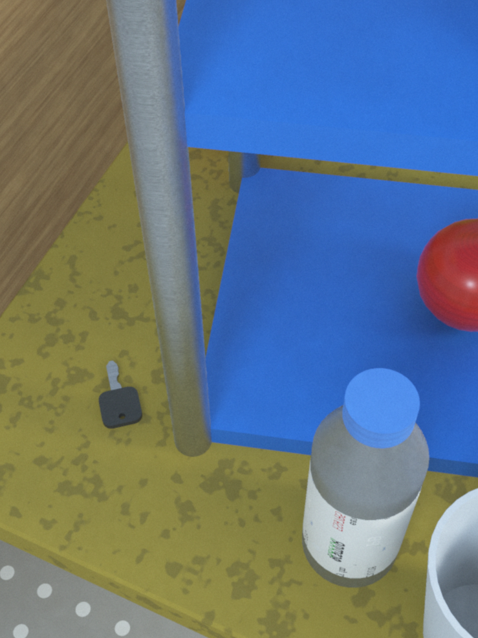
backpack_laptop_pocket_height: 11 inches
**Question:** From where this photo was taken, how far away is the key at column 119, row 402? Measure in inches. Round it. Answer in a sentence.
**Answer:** The camera sees the key at column 119, row 402 at a depth of 22 inches.

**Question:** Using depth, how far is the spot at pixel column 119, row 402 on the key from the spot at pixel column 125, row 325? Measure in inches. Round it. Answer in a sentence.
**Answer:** From the spot at pixel column 119, row 402 on the key to the spot at pixel column 125, row 325 it is 2 inches.

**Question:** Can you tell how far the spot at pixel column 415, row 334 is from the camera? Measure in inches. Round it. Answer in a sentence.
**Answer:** The depth of the spot at pixel column 415, row 334 is 22 inches.

